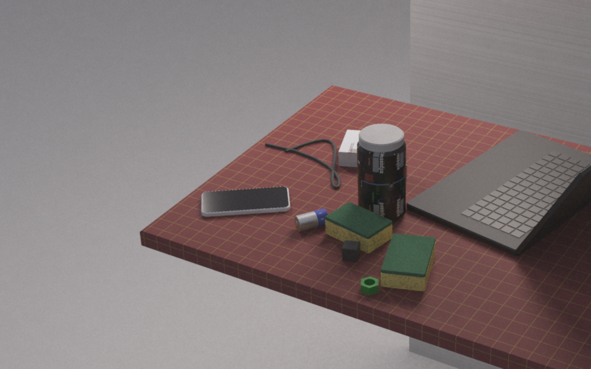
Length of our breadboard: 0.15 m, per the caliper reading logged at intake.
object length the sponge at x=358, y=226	0.1 m
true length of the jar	0.15 m
